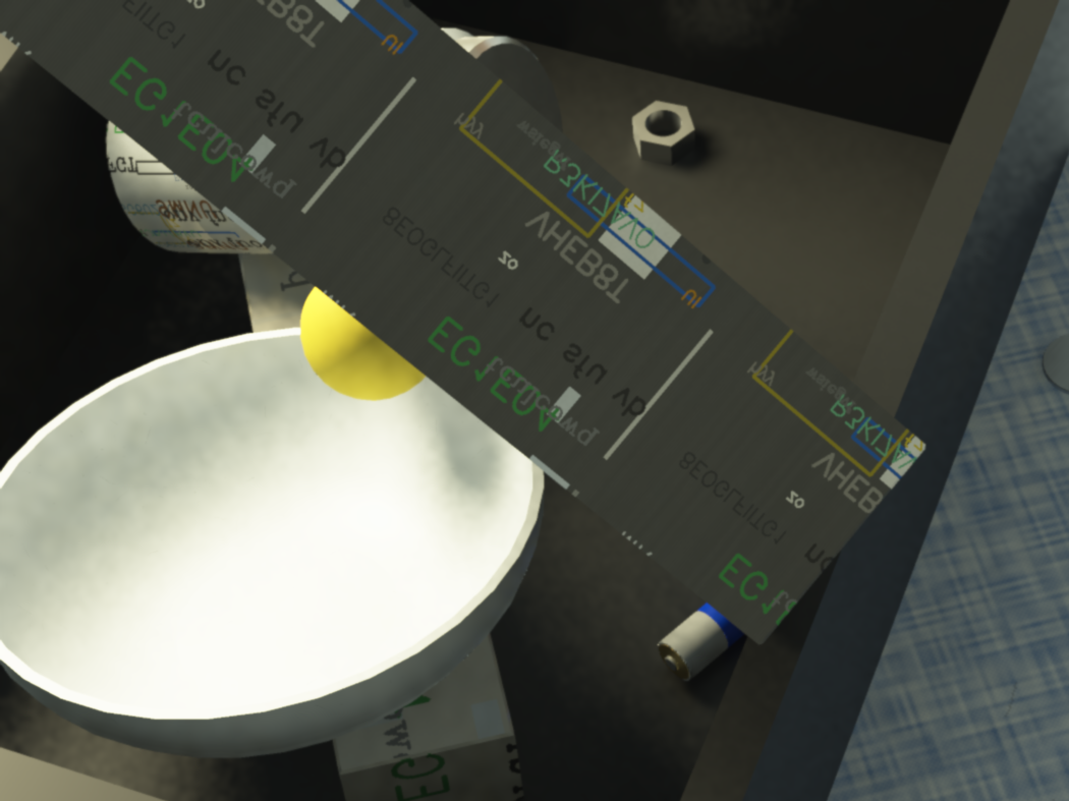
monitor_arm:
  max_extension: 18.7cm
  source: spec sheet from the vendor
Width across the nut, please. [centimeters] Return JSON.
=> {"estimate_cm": 2.1}
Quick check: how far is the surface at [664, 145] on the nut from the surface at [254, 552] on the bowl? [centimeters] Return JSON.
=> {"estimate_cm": 22.3}
